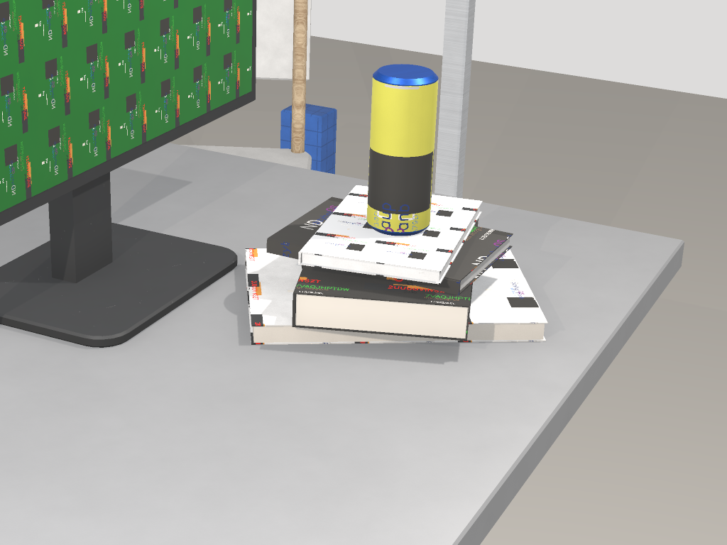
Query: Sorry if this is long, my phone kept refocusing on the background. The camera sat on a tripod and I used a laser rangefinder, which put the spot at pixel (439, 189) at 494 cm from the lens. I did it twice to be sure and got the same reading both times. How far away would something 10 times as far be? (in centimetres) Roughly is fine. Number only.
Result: 4940
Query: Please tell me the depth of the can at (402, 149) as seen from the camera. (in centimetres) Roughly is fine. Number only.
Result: 166
